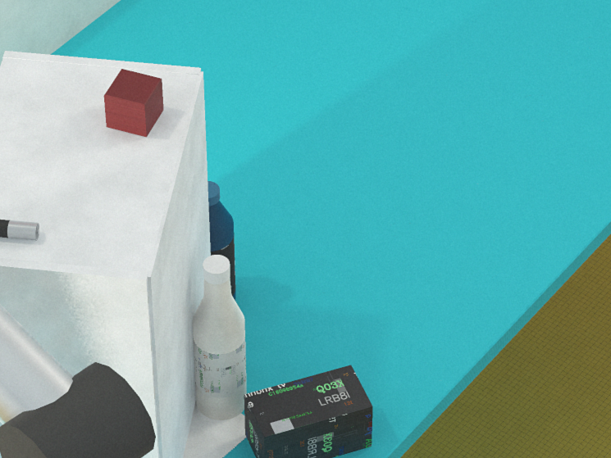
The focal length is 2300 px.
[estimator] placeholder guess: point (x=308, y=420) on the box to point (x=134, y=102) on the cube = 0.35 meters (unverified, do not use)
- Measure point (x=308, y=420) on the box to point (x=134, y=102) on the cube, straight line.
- 0.44 meters
